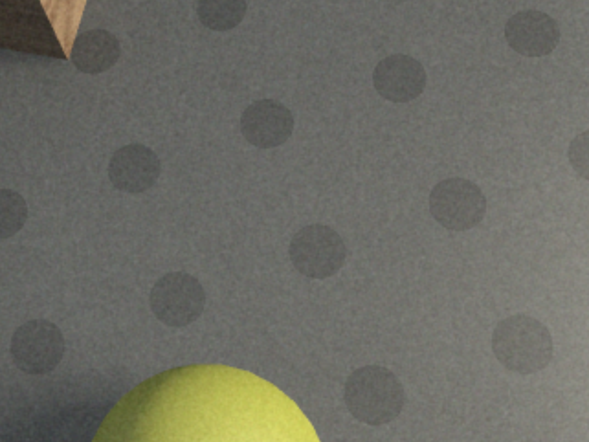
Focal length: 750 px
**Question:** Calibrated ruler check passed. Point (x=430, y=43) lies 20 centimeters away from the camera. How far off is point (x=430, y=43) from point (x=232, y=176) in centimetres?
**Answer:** 6.1 centimeters

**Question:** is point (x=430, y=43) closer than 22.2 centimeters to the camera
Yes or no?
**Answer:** yes

